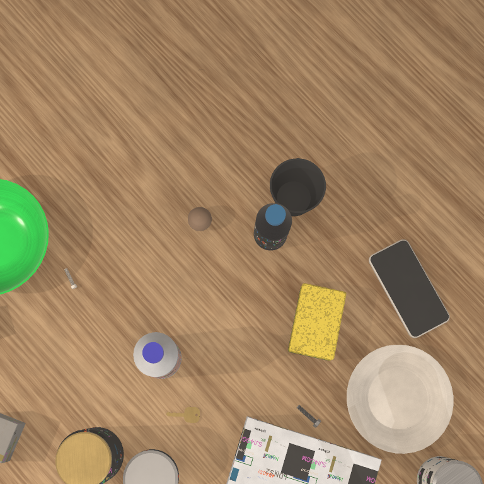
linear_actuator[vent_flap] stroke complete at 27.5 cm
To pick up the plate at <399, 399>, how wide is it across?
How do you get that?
Distance: about 132.7 cm
Edge pixels: (346, 399), (452, 399)
Apparent size = 452 - 346 = 106 px
Focal length: about 840 px
True size = distance * apparent size / focal length = 132.7 * 106 / 840 = 16.7 cm
